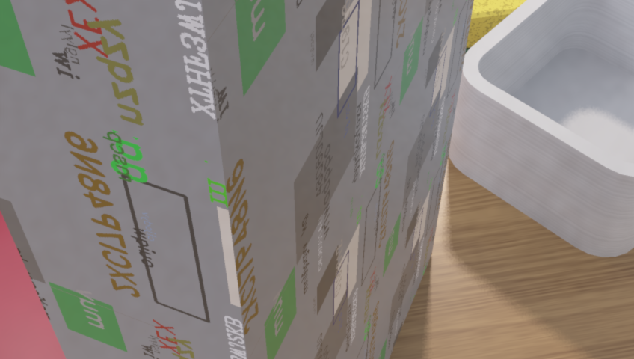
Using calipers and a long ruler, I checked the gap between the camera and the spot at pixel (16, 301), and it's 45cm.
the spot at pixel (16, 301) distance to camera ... 45cm
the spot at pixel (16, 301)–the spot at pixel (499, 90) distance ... 26cm
